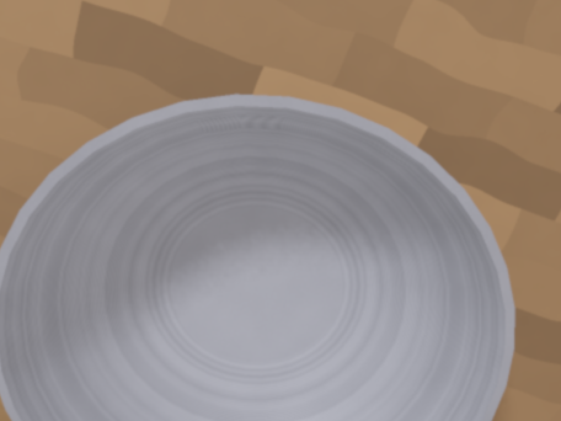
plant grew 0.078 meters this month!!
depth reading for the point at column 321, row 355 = 0.225 meters
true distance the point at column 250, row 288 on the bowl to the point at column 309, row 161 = 0.06 meters
